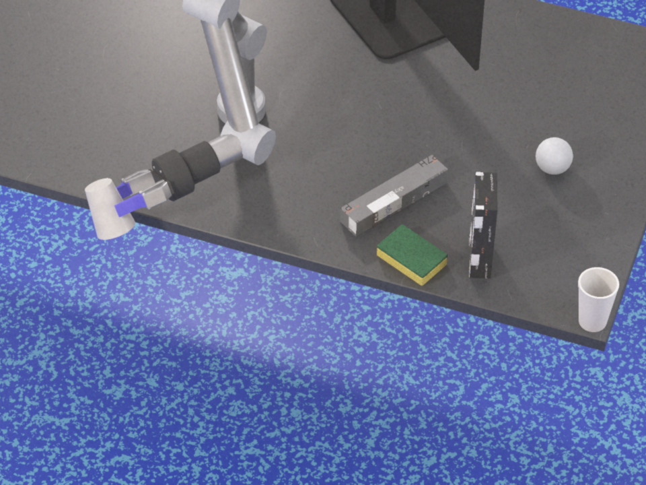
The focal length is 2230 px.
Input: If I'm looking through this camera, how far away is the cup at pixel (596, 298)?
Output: 3.71 meters
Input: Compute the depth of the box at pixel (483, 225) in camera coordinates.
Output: 3.76 meters
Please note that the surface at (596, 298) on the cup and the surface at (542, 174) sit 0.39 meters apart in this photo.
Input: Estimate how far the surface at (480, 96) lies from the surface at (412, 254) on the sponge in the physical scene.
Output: 0.44 meters
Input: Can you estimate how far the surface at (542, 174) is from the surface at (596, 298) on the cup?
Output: 0.39 meters
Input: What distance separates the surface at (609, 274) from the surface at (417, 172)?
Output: 0.43 meters
